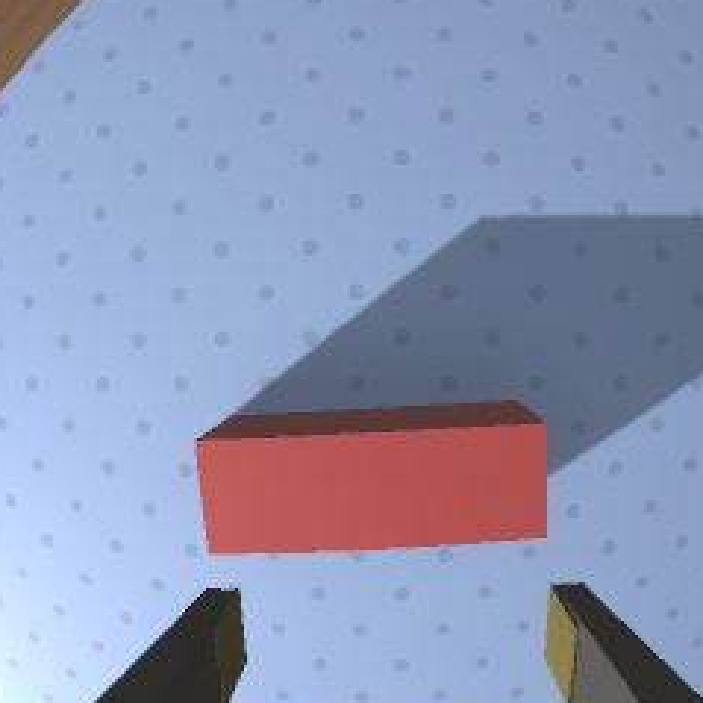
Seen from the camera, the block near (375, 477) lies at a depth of 18.1 cm.
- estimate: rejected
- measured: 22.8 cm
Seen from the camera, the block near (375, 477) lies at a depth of 22.8 cm.
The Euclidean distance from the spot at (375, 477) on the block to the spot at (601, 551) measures 13.3 cm.
